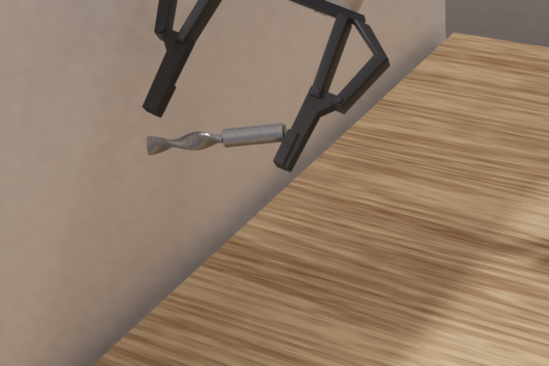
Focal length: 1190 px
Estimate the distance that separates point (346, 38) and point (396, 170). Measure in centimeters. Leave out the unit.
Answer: 27.1
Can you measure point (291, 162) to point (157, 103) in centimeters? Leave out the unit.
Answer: 9.4
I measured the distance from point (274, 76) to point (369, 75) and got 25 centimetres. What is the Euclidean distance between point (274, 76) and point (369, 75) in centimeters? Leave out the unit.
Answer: 25
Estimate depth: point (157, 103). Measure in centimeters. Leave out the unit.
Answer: 74.5
